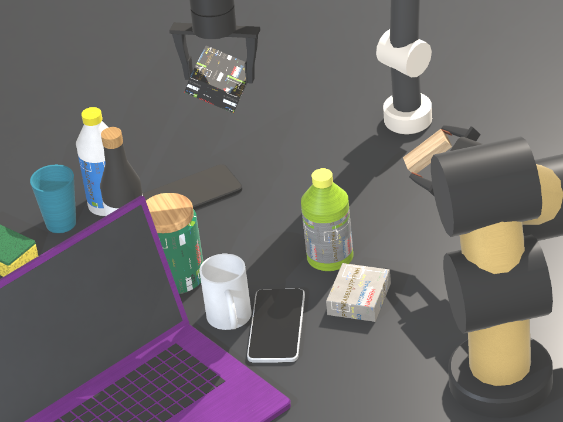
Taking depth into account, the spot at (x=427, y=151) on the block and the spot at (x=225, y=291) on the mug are 0.36 metres apart.
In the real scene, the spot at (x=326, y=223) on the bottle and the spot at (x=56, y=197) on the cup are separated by 0.43 metres, point to point.
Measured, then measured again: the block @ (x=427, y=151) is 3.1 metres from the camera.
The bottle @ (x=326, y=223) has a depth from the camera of 3.09 metres.
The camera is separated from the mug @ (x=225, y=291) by 3.02 metres.
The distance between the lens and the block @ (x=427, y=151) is 3.1 metres.
